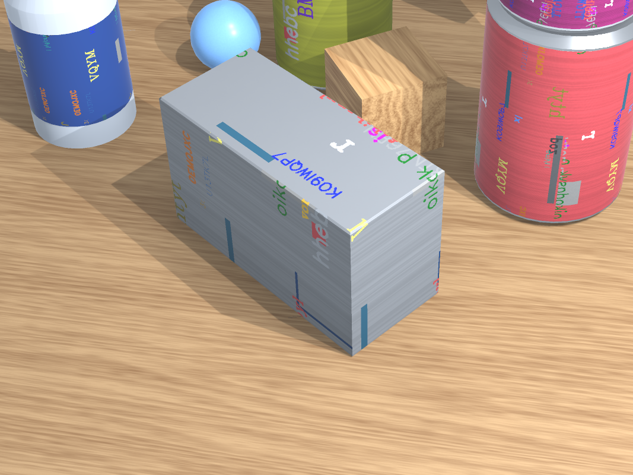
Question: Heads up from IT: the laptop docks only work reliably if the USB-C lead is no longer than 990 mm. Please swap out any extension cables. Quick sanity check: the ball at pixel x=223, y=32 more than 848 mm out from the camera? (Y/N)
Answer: N

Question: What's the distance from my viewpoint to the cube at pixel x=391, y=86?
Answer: approx. 605 mm

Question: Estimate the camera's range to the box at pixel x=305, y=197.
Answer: approx. 505 mm

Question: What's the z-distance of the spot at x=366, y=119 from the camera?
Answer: approx. 608 mm

